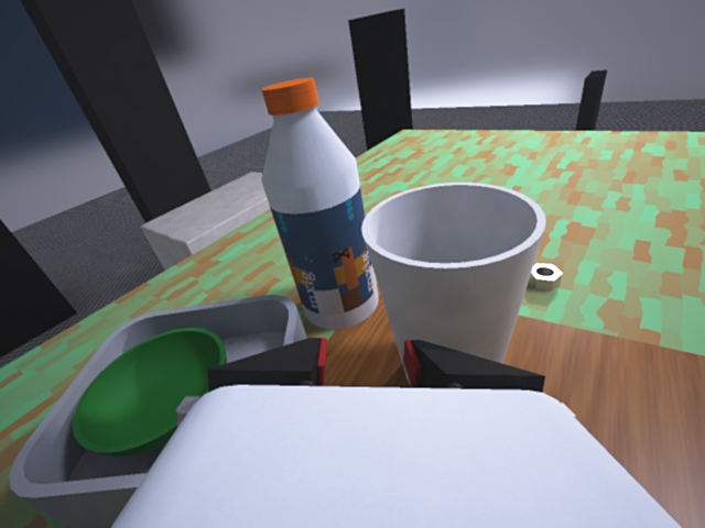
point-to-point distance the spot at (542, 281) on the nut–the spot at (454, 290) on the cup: 157 mm
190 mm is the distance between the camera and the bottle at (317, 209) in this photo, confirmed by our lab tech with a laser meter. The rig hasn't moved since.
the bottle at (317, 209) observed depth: 190 mm
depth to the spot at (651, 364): 180 mm
